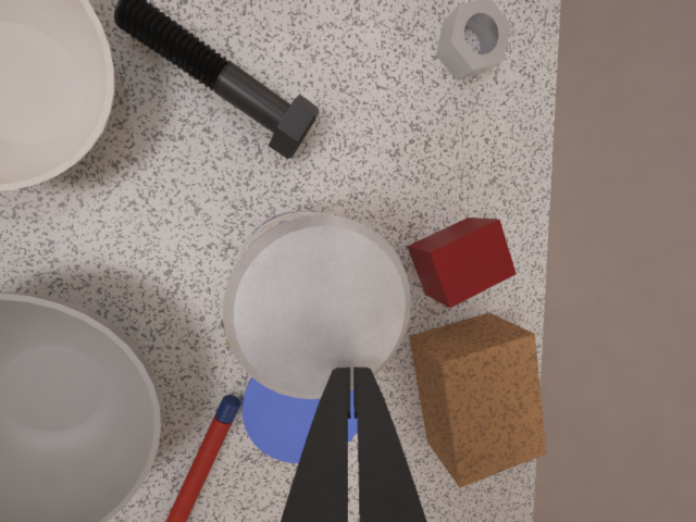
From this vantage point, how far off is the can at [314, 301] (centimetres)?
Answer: 13.6 centimetres
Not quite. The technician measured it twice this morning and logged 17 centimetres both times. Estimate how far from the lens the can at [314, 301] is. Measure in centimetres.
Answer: 17 centimetres
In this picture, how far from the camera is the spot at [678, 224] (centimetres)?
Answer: 59.4 centimetres
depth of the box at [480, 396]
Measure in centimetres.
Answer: 29.1 centimetres
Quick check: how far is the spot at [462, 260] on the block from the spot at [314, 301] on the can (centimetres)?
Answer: 16.1 centimetres
